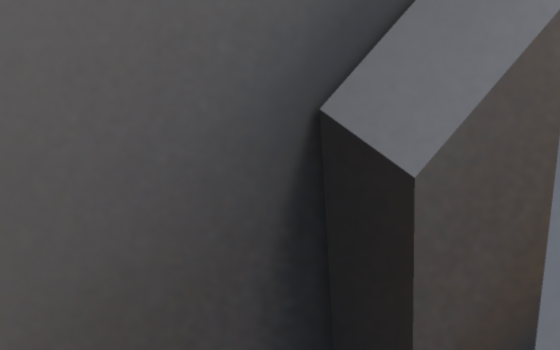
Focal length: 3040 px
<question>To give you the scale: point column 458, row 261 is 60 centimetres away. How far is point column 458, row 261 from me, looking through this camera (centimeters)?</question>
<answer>60 centimetres</answer>
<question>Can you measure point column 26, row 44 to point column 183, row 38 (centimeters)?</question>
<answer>5 centimetres</answer>
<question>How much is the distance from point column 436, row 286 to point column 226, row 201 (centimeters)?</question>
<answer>8 centimetres</answer>
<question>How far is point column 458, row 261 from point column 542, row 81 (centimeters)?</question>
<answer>5 centimetres</answer>
